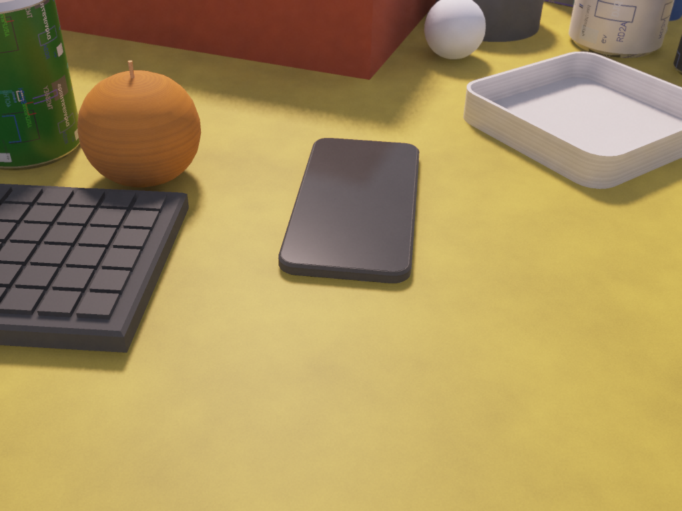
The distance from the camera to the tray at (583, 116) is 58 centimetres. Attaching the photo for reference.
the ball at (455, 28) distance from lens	64 centimetres
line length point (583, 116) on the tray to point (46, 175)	39.2 centimetres
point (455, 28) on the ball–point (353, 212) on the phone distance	26.5 centimetres
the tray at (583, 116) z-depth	58 centimetres
